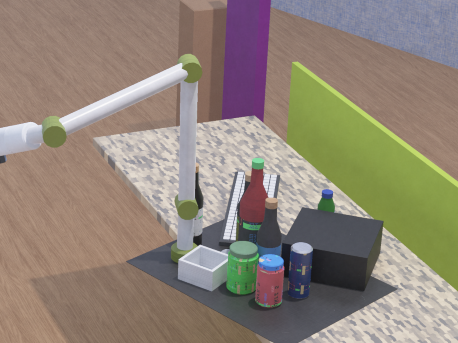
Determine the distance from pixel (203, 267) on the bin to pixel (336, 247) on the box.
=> 33 cm
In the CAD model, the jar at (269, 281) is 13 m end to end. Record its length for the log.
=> Roughly 13 cm. The 13 m figure must have the wrong number or unit.
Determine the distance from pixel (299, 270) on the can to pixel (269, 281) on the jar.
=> 9 cm
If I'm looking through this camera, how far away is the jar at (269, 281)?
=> 328 cm
